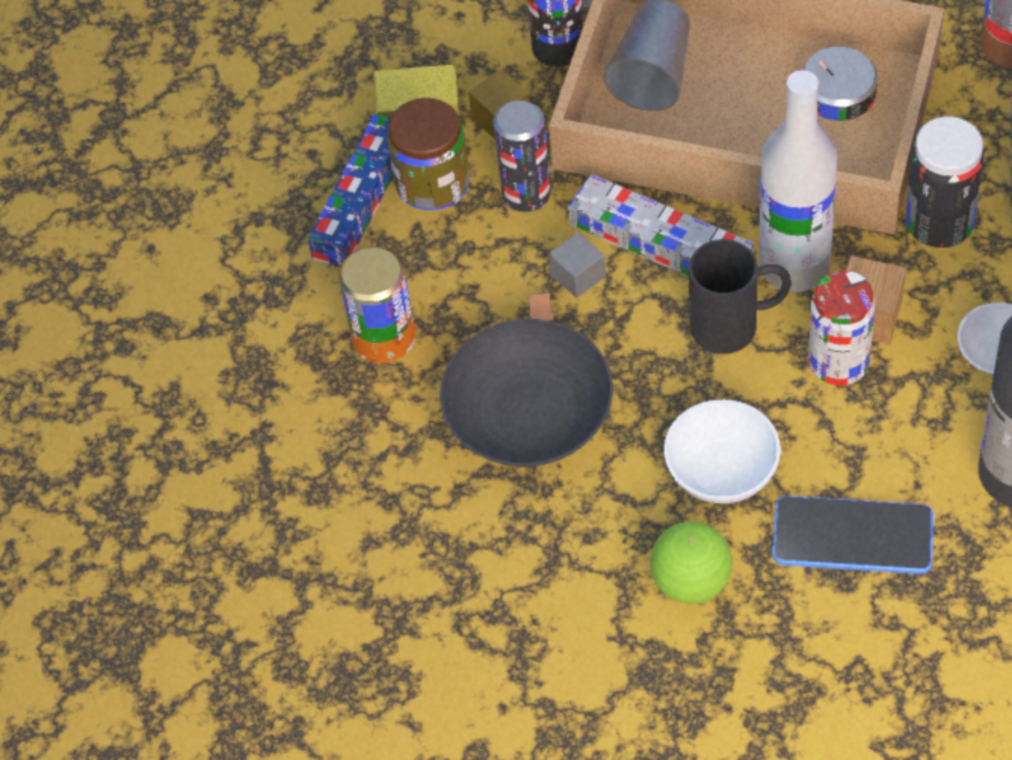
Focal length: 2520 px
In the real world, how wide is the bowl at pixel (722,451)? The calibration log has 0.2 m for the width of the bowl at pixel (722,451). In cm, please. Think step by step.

Actual size ≈ 20.0 cm (your figure)
Answer: 20.0 cm
